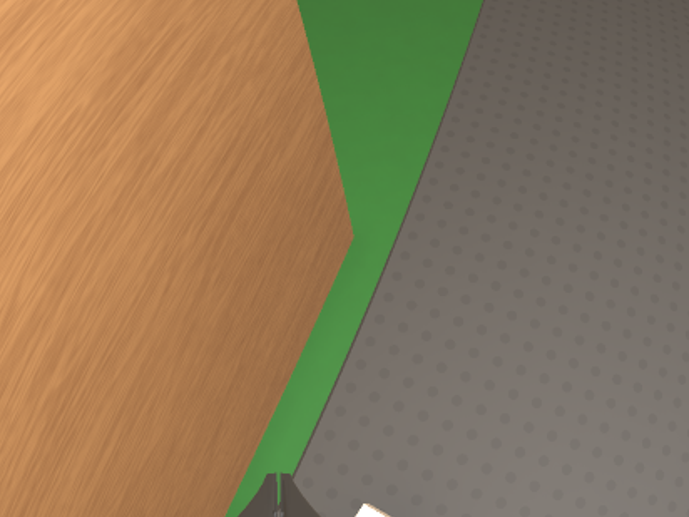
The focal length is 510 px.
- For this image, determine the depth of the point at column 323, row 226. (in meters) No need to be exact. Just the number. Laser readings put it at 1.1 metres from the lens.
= 1.1
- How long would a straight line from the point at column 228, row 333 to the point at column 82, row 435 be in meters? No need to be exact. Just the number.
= 0.33
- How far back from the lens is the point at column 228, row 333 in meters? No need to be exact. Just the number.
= 0.81
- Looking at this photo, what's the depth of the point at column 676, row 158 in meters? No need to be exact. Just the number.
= 0.33
